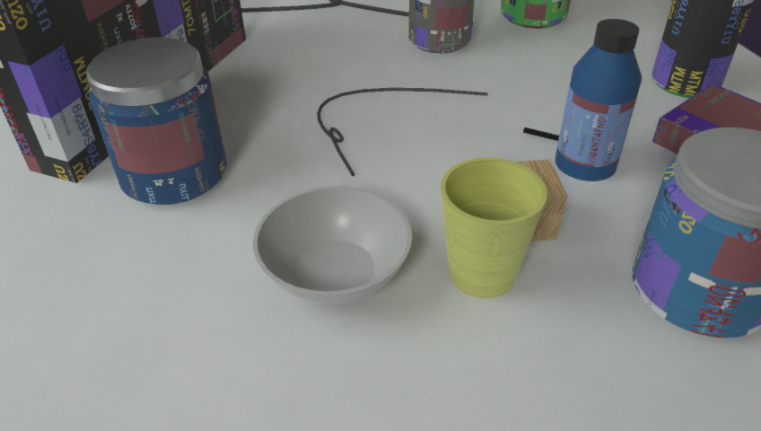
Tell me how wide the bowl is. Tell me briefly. Probably around 10.5 centimetres.
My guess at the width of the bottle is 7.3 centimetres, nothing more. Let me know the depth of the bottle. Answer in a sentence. The camera is 49.5 centimetres from the bottle.
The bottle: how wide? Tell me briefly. Looks like 5 centimetres.
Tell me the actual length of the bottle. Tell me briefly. Around 12.8 centimetres, longest side.
